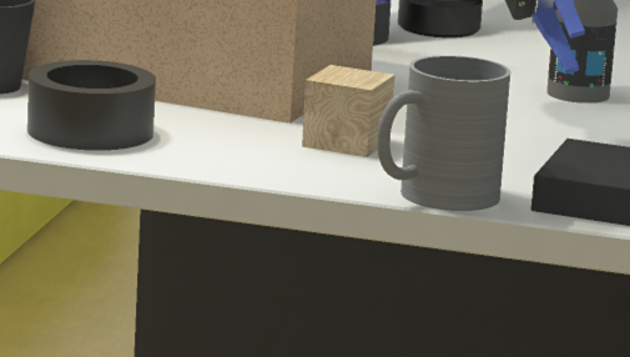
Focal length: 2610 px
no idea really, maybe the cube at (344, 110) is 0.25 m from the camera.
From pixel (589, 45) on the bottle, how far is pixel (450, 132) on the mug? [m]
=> 0.37 m
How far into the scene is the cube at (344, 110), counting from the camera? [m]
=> 2.14 m
